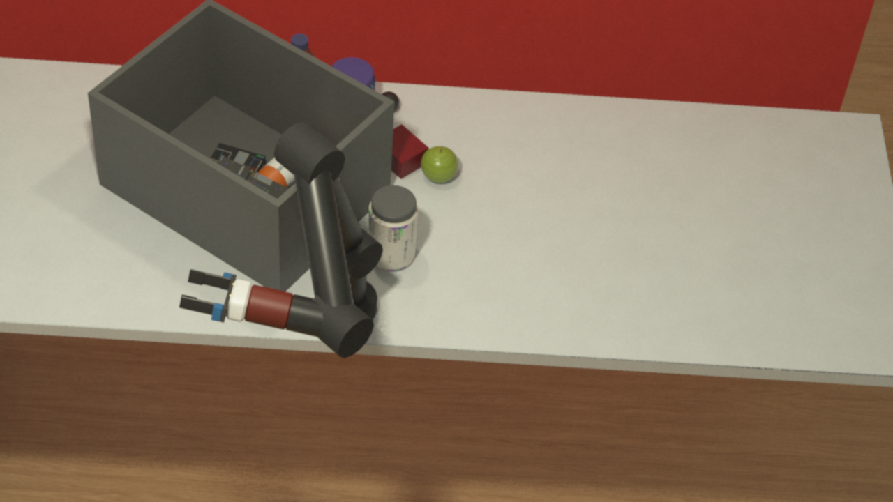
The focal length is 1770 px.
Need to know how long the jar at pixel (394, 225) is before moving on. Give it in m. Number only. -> 0.15
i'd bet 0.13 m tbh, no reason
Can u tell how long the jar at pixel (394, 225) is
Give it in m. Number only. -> 0.15
